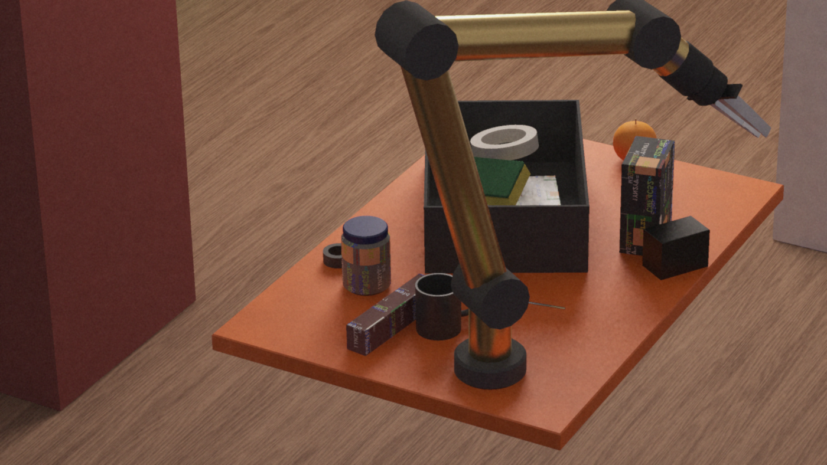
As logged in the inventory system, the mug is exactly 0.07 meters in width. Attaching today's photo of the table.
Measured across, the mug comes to 0.07 meters.
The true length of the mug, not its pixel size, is 0.11 meters.
